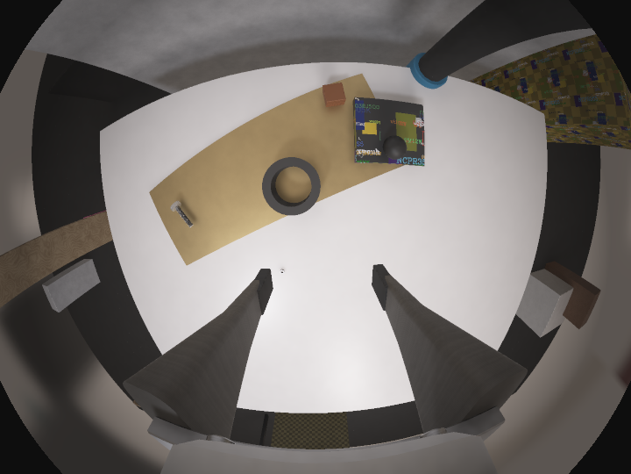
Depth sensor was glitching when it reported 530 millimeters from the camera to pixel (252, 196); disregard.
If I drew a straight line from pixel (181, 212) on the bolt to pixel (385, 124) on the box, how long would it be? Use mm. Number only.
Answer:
481
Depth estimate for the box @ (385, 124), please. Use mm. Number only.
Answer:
367
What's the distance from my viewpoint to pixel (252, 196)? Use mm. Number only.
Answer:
440
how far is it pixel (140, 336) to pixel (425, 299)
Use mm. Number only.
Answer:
2843
